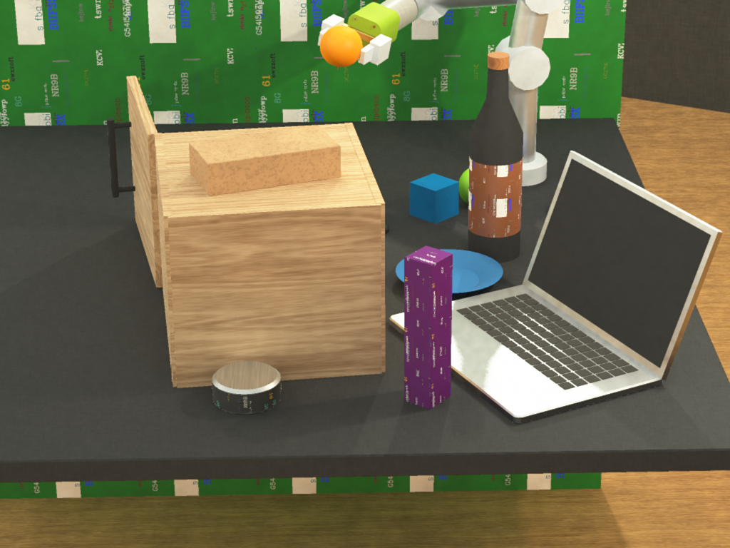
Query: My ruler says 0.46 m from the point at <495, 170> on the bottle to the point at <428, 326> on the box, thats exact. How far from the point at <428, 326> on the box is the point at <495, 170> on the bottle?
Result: 0.46 m
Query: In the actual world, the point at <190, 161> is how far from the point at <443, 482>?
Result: 1.37 m
